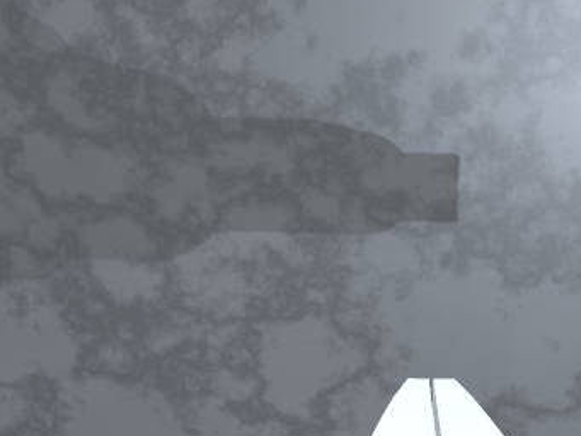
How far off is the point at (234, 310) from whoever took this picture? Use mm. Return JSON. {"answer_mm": 281}
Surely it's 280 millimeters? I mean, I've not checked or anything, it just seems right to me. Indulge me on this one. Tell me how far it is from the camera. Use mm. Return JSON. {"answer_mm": 281}
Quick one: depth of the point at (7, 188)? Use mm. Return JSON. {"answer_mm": 277}
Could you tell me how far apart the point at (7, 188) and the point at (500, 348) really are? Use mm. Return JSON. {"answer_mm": 188}
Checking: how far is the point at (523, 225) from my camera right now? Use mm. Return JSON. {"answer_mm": 249}
